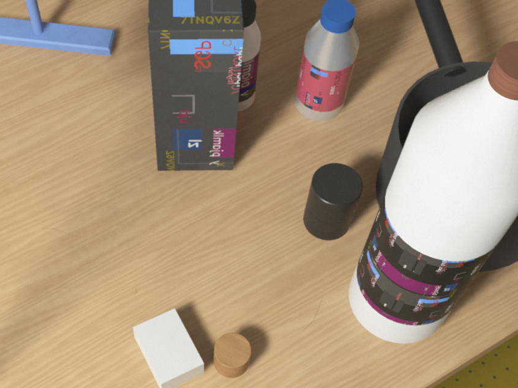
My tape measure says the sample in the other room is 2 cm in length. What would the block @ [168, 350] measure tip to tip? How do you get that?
Depth ≈ 66.3 cm
Opposite edges: (152, 318), (184, 381)
Size in the image = √((184 - 152)² + (381 - 318)²) = 71 px
Focal length ≈ 790 px
True size = depth × size in the image / focal length = 66.3 × 71 / 790 = 6.0 cm
